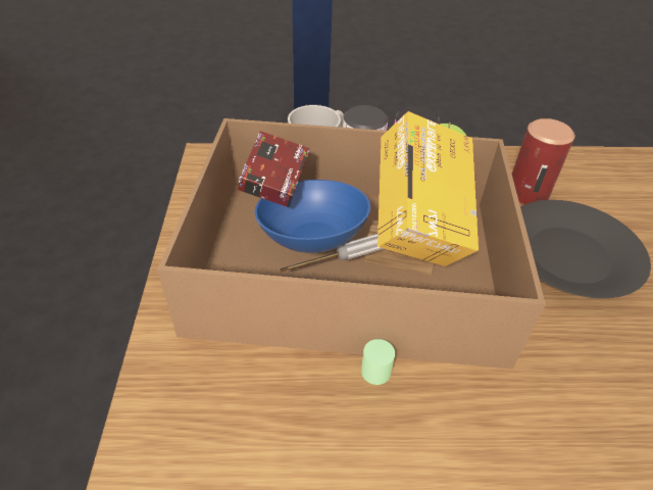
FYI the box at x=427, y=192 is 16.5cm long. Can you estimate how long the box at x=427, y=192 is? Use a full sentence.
The span of the box at x=427, y=192 along its longest direction is 16.5cm.
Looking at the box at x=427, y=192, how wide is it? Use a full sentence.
In reality, the box at x=427, y=192 is 11cm wide.
